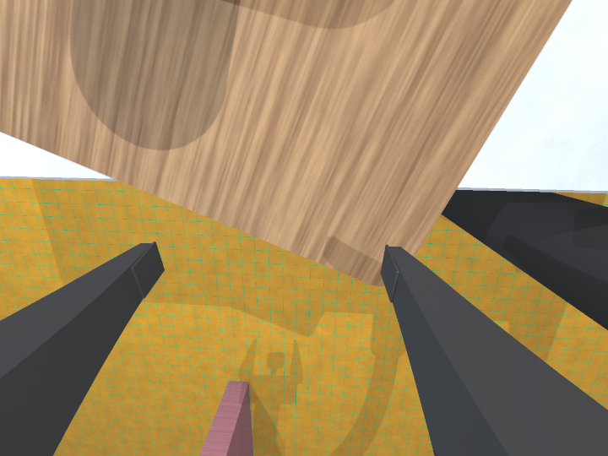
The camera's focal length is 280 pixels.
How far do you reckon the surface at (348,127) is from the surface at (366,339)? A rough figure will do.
Approximately 108 cm

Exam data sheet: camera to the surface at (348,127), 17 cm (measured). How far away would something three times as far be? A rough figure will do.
51 cm

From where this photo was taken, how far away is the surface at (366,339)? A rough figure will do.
Approximately 107 cm

